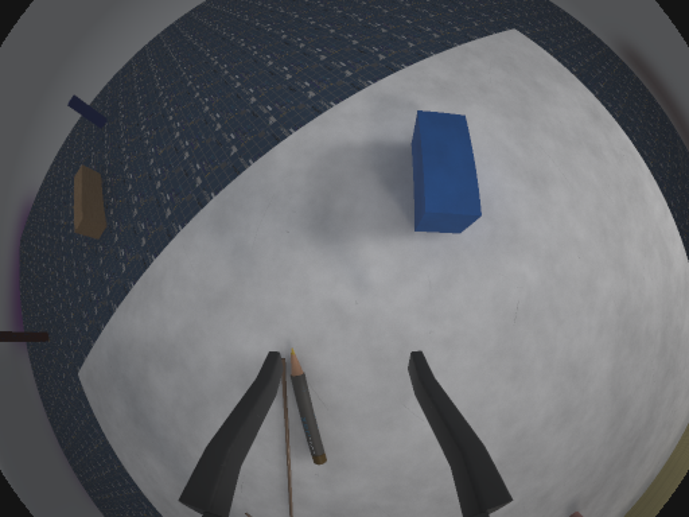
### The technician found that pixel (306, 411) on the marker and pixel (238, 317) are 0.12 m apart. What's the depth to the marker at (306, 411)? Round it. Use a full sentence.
Seen from the camera, the marker at (306, 411) lies at a depth of 0.21 m.

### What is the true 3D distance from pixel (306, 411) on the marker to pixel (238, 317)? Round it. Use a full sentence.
A straight line from pixel (306, 411) on the marker to pixel (238, 317) would be 0.12 m long.

